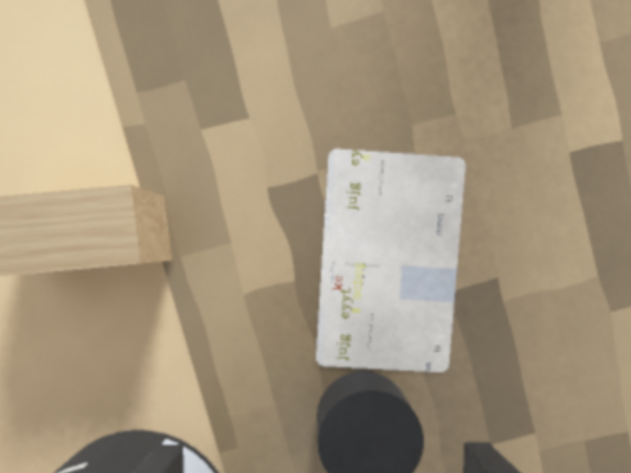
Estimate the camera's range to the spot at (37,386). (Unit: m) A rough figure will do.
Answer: Roughly 0.21 m.
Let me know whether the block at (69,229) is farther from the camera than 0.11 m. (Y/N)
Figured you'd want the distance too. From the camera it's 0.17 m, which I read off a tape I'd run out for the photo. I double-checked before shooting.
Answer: Y.
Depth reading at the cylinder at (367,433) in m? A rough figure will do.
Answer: 0.18 m.
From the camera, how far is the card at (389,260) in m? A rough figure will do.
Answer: That's 0.21 m.
